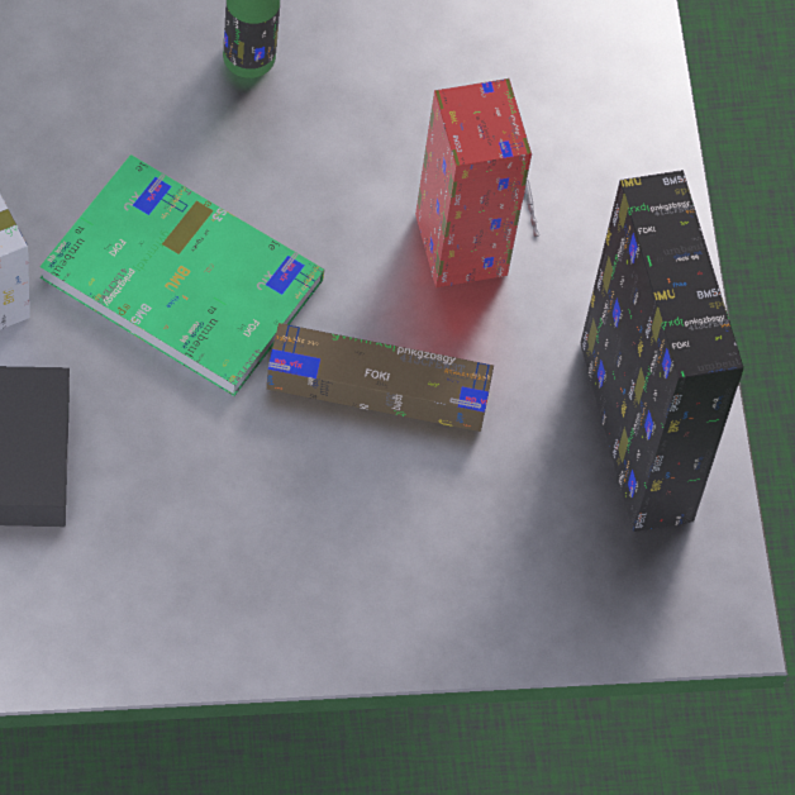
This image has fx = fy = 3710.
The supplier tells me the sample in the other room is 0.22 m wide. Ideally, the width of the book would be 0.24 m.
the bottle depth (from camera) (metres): 3.29
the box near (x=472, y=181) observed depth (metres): 3.12
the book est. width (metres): 0.2
